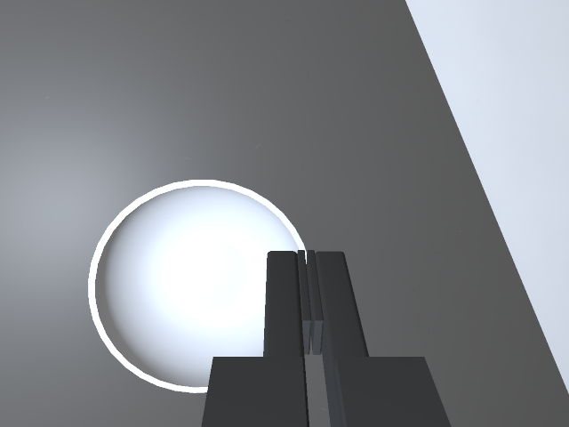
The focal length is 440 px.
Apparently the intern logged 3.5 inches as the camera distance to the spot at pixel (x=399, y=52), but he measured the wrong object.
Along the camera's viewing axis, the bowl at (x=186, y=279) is 9.5 inches out.
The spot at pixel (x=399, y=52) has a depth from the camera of 9.6 inches.
